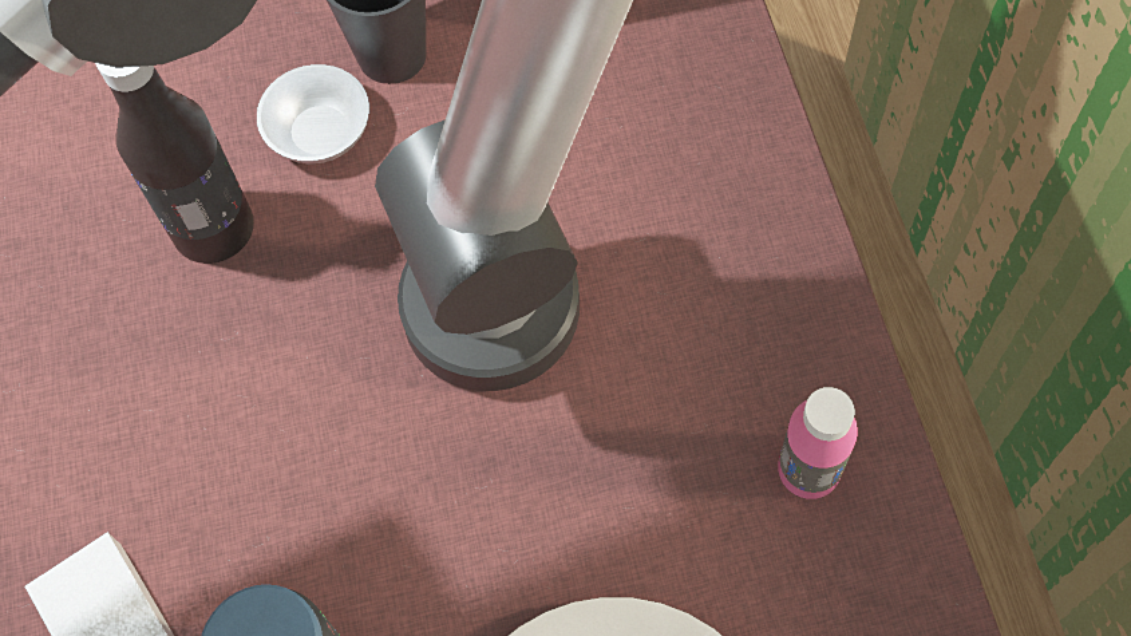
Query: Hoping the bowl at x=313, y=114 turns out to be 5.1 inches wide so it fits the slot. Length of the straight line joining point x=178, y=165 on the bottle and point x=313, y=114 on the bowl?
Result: 7.4 inches.
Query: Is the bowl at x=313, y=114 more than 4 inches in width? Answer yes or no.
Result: No.
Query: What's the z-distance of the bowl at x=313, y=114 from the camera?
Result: 45.3 inches.
